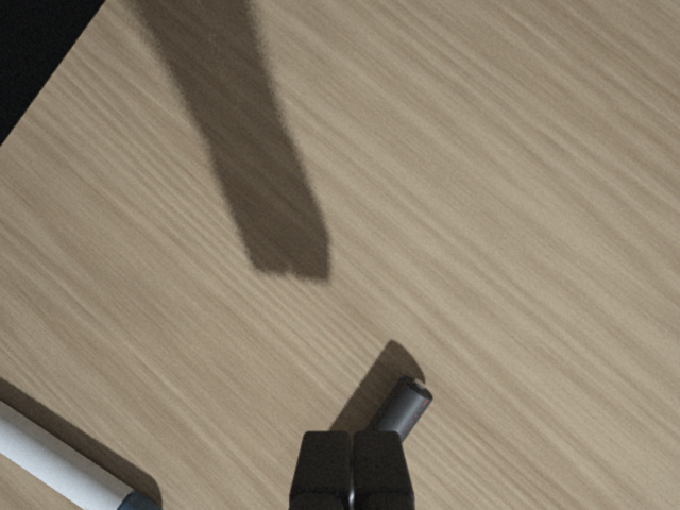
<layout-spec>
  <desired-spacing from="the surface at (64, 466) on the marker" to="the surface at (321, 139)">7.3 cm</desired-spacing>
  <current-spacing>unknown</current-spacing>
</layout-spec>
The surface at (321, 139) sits 15.3 cm from the camera.
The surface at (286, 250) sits 15.6 cm from the camera.
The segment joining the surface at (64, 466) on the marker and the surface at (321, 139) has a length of 12.3 cm.
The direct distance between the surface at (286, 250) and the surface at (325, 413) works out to 4.9 cm.
